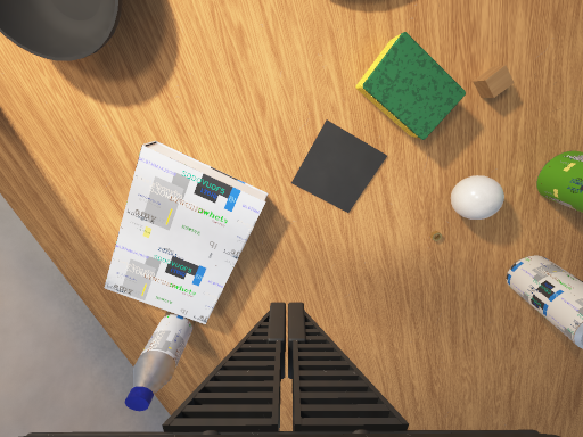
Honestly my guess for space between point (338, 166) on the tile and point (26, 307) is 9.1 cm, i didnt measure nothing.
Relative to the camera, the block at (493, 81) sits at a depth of 29.7 cm.
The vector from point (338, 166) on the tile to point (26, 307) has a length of 51.8 cm.
